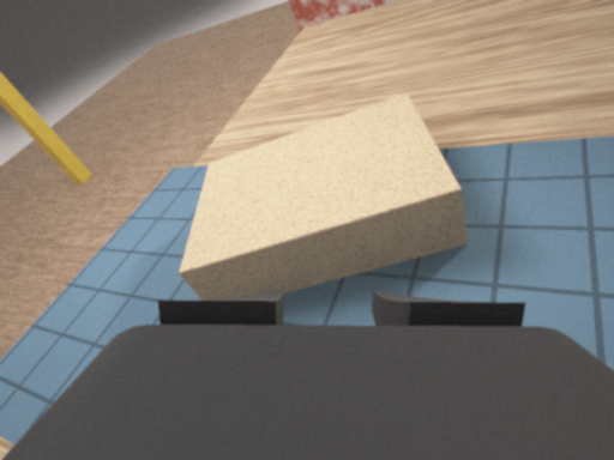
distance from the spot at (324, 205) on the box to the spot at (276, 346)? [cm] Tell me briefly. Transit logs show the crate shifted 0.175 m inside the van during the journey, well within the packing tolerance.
Looks like 19 cm.

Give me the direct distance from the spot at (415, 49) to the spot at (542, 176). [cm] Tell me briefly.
About 30 cm apart.

